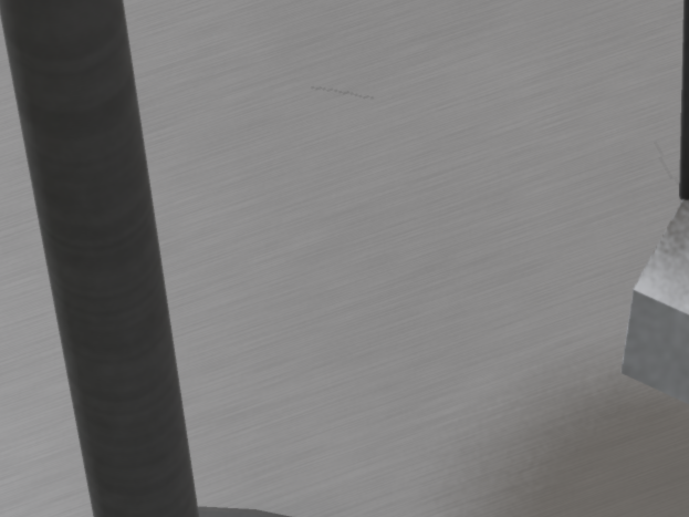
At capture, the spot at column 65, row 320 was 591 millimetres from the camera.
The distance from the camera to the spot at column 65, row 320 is 591 millimetres.
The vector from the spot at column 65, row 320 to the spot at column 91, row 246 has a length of 22 millimetres.
